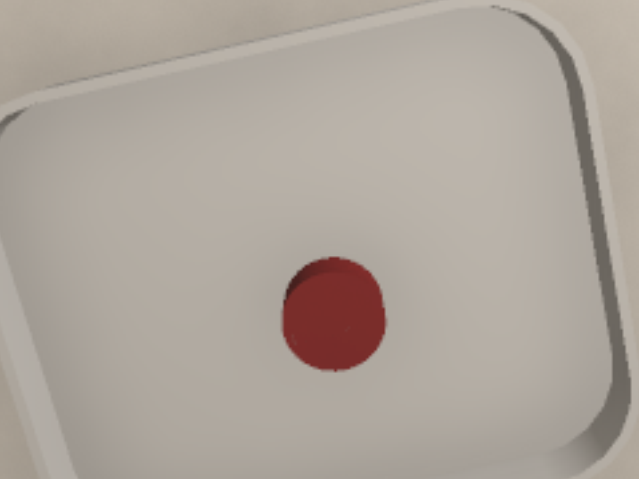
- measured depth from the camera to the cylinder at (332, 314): 35.4 cm
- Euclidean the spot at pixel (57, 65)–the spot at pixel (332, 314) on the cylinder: 14.5 cm
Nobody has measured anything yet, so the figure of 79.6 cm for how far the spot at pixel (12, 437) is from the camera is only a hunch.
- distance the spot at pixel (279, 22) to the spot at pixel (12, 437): 21 cm
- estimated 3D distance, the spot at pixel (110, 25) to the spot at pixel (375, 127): 11 cm
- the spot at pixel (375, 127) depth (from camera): 35.3 cm
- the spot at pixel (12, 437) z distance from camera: 39.5 cm
